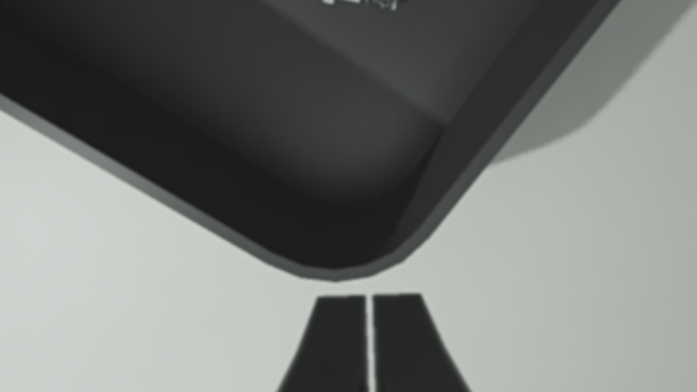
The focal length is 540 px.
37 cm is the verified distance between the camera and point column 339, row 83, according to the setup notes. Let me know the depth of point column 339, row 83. The stated value is 37 cm.
